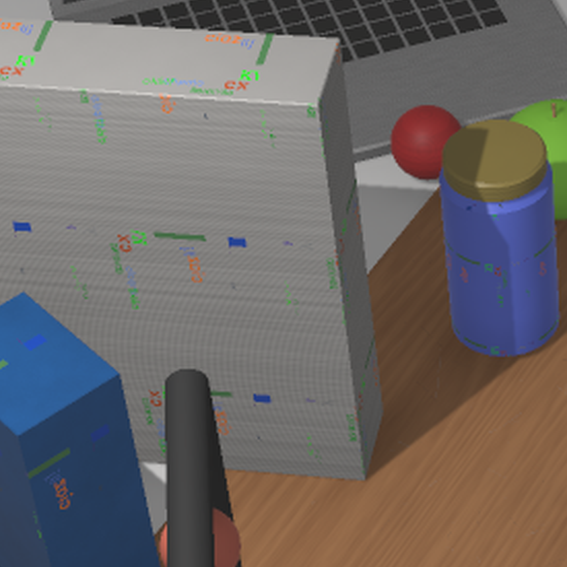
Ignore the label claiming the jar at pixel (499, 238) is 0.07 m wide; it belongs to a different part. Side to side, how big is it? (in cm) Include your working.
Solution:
Distance ≈ 162.3 cm
Edges: (446, 242), (553, 233)
Apparent span = √((553 − 446)² + (242 − 233)²) = 107 px
Focal length ≈ 2680 px
Real span = distance × apparent span / focal length = 162.3 × 107 / 2680 = 6.5 cm
